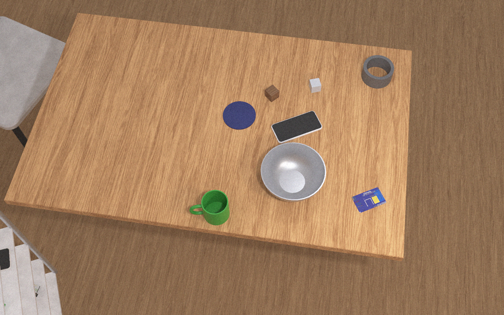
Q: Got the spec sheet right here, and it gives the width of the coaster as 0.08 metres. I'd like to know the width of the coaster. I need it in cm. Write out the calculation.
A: True size = 8.0 cm (as stated)
So the width is 8.0 cm.
